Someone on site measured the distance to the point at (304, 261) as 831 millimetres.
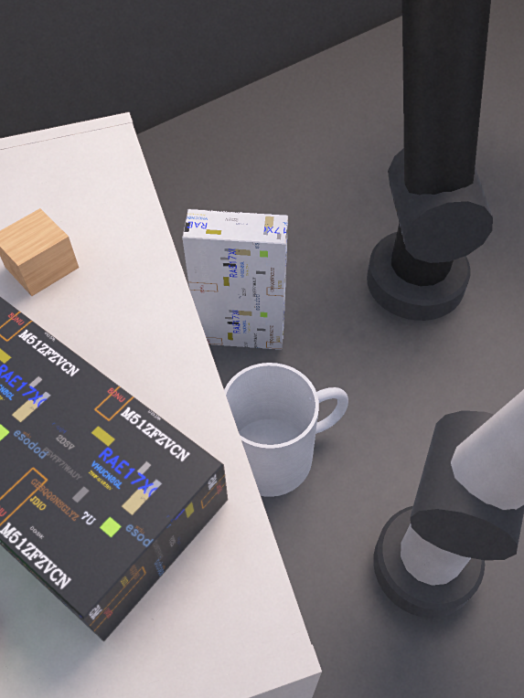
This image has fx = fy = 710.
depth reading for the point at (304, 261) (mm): 831
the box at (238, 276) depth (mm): 665
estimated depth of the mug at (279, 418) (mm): 705
